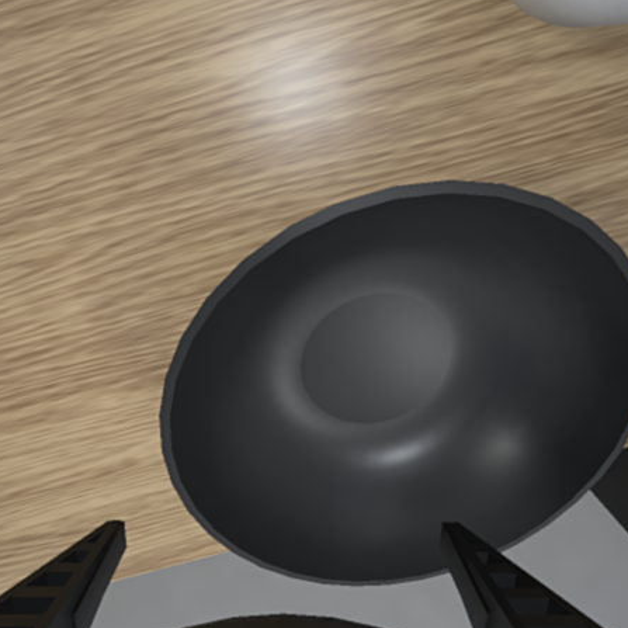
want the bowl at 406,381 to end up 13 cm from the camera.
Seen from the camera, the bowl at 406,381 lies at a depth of 18 cm.
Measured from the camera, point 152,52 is 12.1 cm away.
